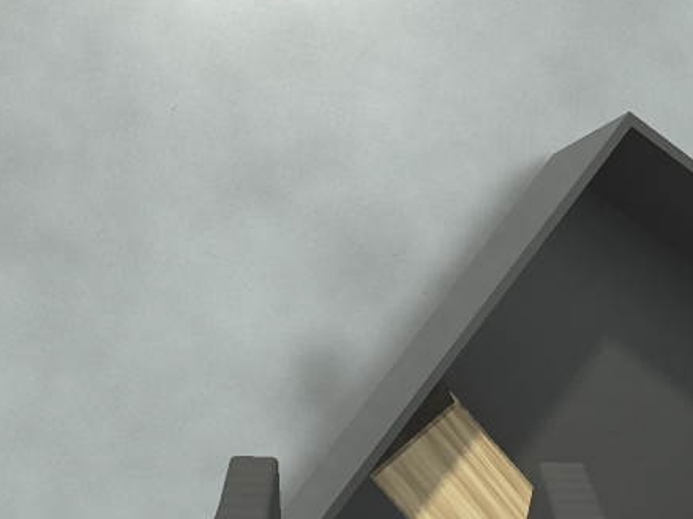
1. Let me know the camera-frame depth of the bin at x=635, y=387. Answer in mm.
197 mm.
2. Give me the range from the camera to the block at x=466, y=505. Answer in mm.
172 mm.
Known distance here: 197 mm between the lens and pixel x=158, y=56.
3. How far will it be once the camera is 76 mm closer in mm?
121 mm.
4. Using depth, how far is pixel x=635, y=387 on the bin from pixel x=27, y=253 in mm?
185 mm.
